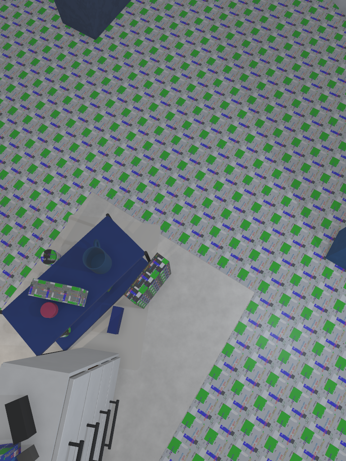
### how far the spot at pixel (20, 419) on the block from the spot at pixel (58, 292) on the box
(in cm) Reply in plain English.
Straight line: 42 cm.

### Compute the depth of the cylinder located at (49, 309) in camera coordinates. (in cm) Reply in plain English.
112 cm.

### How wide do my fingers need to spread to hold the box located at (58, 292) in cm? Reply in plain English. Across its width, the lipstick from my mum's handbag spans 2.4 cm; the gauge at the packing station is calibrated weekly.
Around 5 cm, I'd say.

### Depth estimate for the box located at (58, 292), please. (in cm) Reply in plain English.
106 cm from the camera.

